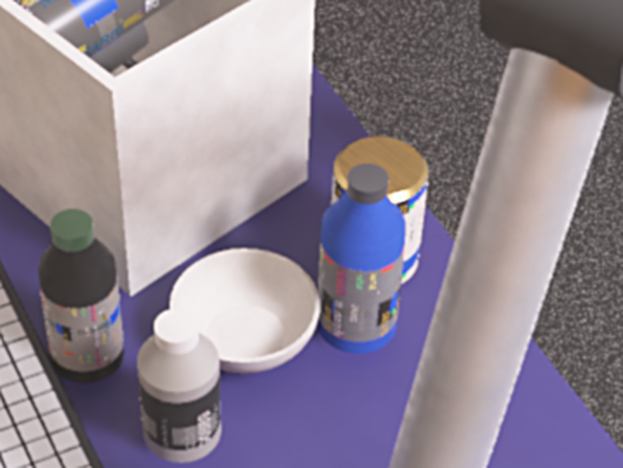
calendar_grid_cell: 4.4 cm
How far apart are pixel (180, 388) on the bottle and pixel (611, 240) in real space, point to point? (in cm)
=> 162.5 cm
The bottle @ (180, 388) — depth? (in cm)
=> 105.2 cm
